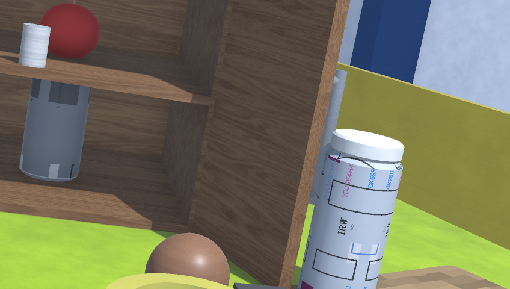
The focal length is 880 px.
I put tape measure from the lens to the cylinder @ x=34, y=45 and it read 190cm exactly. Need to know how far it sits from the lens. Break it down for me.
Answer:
Distance = 190.0 cm (your figure)
There's nothing to calculate: the depth is 190.0 cm.
